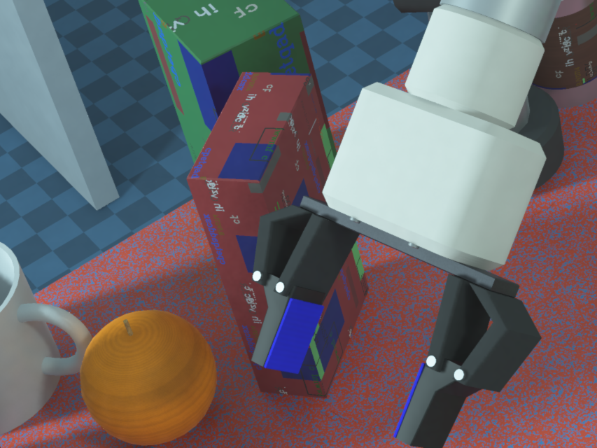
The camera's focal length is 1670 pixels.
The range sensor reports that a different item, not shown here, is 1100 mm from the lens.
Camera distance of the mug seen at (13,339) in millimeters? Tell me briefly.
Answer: Maybe 922 mm.
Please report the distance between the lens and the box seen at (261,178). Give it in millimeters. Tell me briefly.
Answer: Maybe 811 mm.
